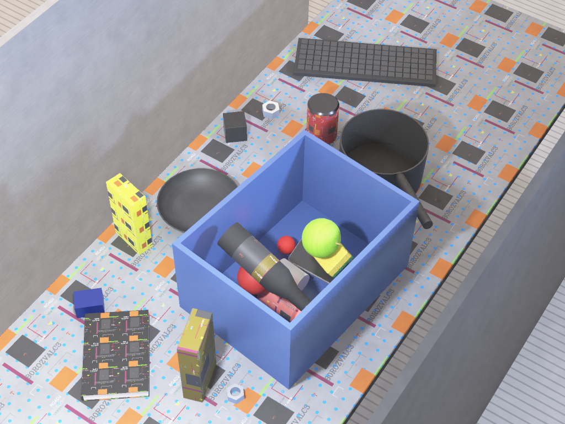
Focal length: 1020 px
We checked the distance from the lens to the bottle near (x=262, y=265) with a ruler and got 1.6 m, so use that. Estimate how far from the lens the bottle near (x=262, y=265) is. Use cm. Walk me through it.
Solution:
Distance ~ 160.0 cm (from the question)
No estimate is needed, so the answer is 160.0 cm.
